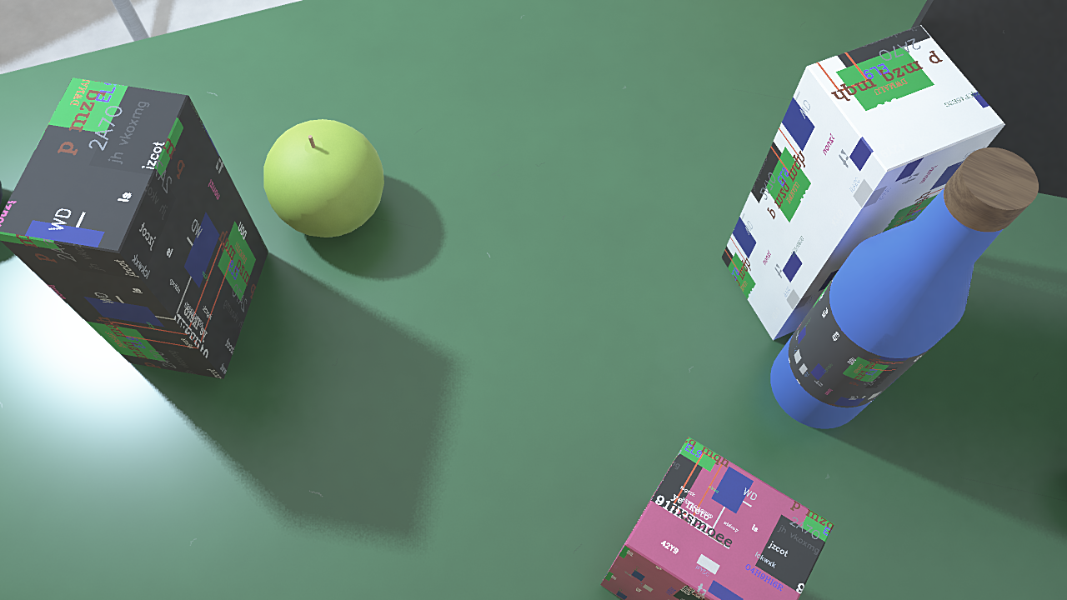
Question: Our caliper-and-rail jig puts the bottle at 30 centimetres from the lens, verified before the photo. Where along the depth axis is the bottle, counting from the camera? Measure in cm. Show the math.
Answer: Distance ≈ 30.0 cm, as given
No estimate is needed, so the answer is 30.0 cm.
